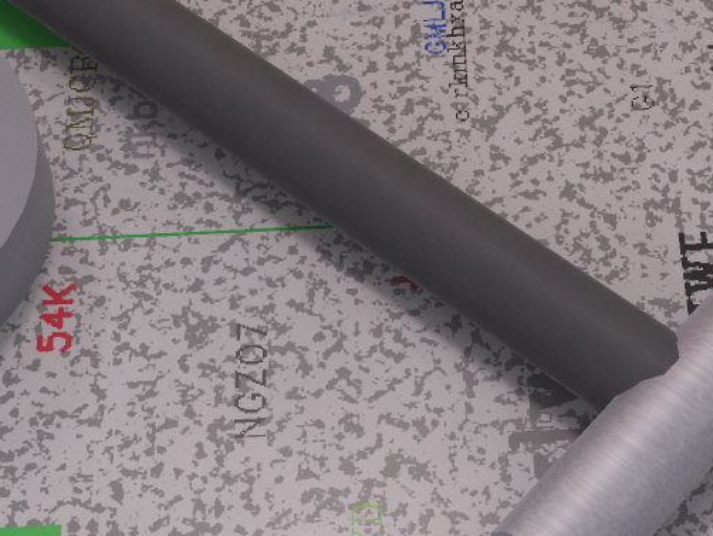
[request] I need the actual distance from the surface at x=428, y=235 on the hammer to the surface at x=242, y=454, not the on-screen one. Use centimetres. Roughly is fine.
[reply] 7 cm.
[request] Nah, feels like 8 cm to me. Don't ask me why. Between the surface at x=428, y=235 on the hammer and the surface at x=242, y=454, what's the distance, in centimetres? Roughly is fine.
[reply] 7 cm.
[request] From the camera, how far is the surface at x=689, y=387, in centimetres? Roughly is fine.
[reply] 48 cm.
